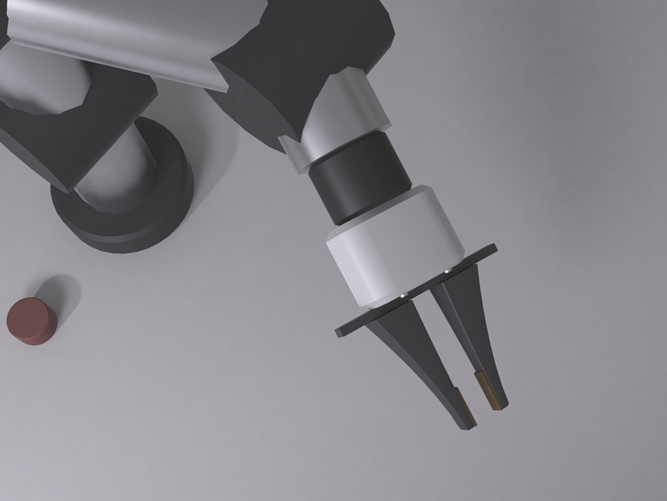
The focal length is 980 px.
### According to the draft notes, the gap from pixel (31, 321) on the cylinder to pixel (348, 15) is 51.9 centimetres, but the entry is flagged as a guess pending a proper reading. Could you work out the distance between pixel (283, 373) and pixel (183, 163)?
approx. 19.4 centimetres

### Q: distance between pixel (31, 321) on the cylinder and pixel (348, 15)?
approx. 38.2 centimetres

